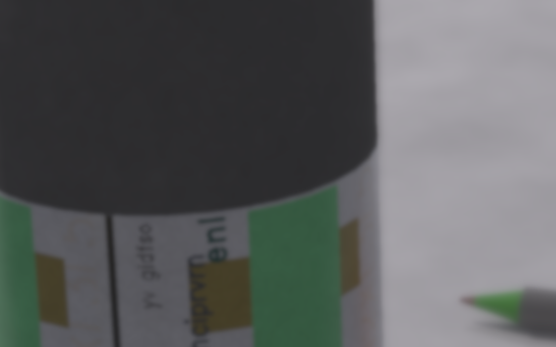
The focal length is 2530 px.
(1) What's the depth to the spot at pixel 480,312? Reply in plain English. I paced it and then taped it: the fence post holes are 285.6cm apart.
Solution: Approximately 59.4cm.
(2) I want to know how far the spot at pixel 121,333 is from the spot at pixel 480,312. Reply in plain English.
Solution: Estimated: 25.5cm.
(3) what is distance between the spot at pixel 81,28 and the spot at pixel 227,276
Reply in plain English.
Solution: Looks like 4cm.
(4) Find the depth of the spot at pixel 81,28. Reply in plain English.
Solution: Estimated at 33.6cm.
